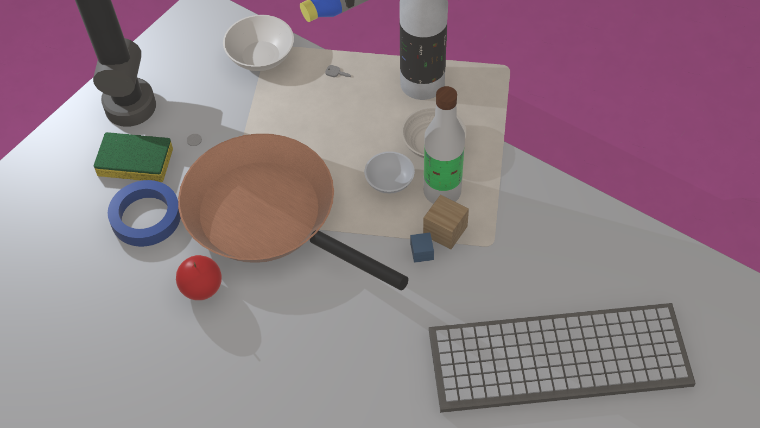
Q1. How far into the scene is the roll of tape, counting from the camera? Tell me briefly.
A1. 5.7 feet, roughly.

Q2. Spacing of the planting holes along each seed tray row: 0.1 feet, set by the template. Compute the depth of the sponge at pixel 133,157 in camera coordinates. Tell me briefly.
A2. Looks like 5.8 feet.

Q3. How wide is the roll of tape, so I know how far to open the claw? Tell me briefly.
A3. Something like 0.4 feet.

